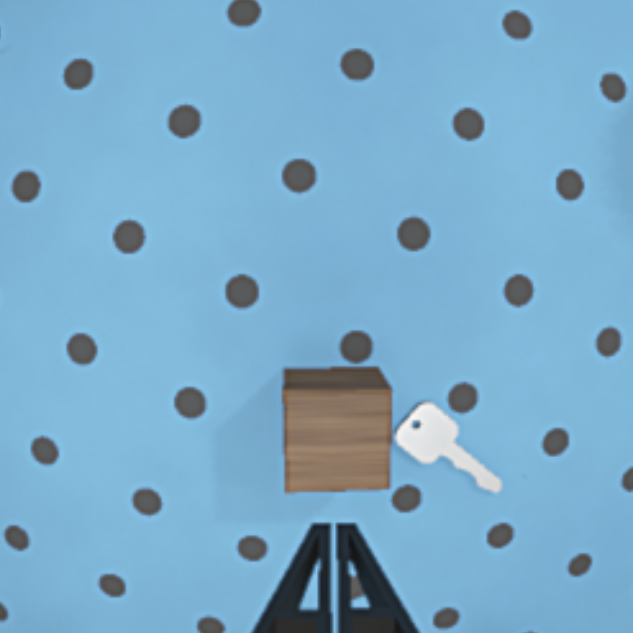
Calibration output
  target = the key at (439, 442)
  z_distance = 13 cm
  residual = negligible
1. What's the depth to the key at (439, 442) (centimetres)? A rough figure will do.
13
